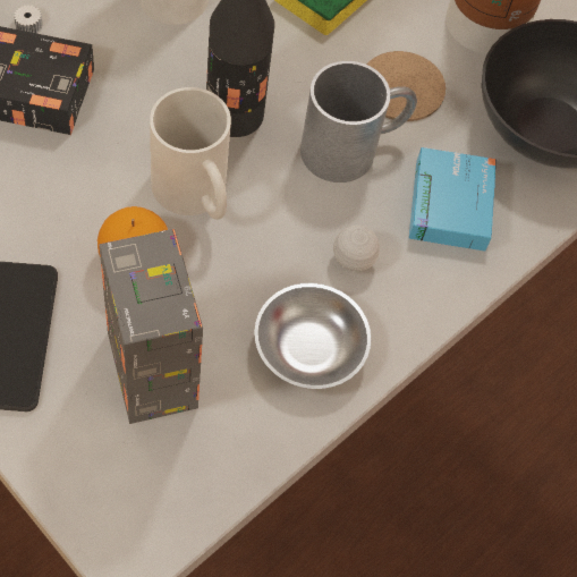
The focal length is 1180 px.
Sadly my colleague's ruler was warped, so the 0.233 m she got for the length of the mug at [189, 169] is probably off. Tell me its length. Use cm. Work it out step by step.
Distance ≈ 110.6 cm
Opposite edges: (185, 214), (192, 87)
Size in pixels = √((192 − 185)² + (214 − 87)²) = 127 px
Real size = distance × size in pixels / focal length = 110.6 × 127 / 1180 = 11.9 cm
